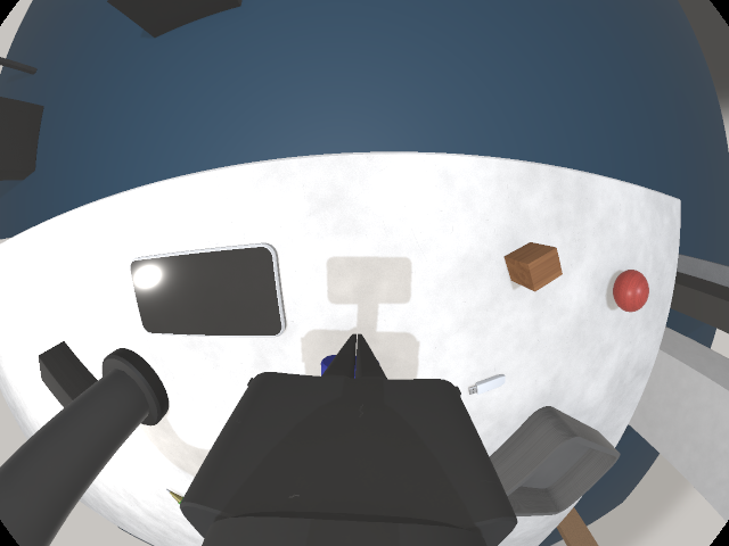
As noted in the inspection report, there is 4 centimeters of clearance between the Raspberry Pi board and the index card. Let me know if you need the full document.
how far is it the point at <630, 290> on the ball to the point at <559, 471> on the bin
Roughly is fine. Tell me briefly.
Around 30 centimeters, point to point.
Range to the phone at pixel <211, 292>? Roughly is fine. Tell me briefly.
Close to 18 centimeters.
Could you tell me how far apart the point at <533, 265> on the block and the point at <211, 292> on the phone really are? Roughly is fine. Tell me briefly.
Approximately 23 centimeters.
